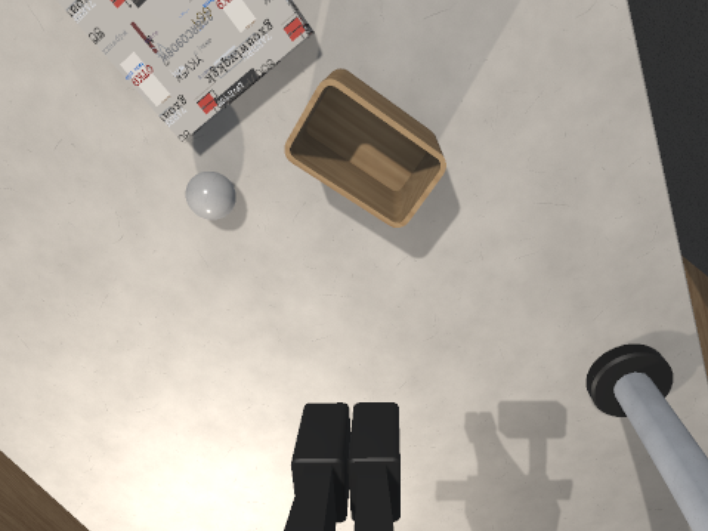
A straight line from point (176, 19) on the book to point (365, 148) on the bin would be 18 cm long.
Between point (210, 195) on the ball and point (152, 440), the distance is 35 cm.
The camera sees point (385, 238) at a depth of 51 cm.
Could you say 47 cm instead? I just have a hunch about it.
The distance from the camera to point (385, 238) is 51 cm.
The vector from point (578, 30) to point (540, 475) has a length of 51 cm.
